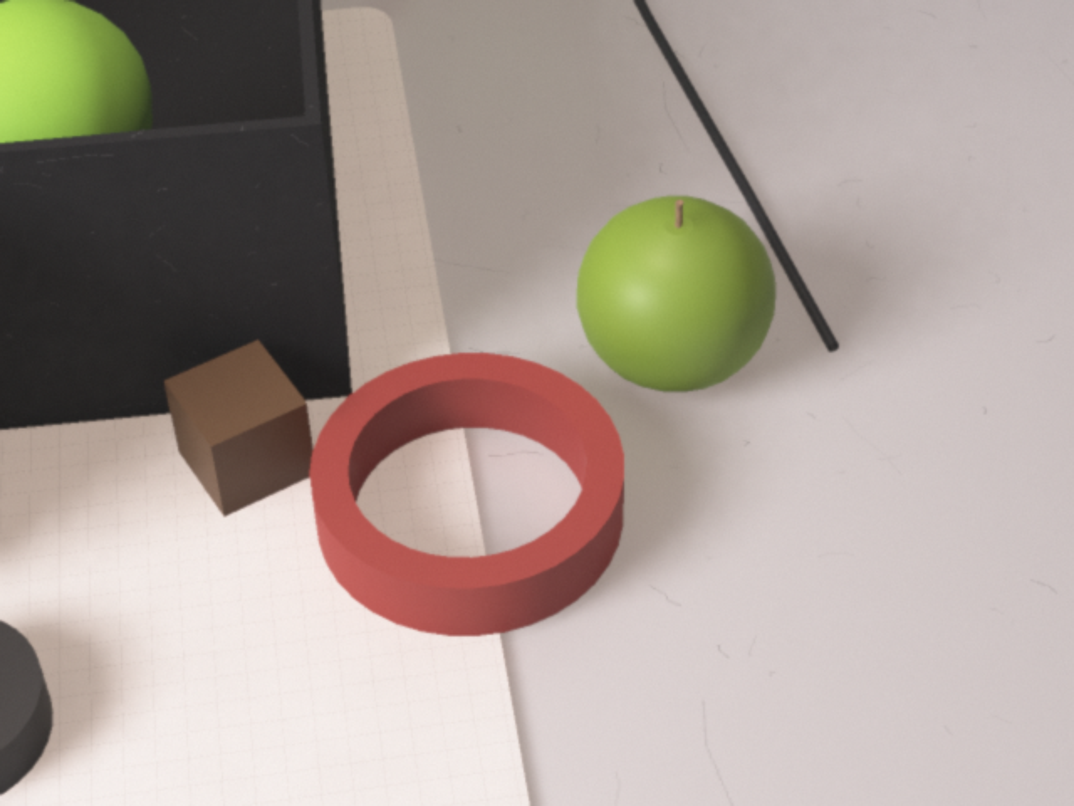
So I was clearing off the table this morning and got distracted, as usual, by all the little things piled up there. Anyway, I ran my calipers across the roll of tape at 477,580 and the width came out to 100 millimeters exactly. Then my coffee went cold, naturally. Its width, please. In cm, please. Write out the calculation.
Physical size ≈ 10.0 cm (given)
Answer: 10.0 cm
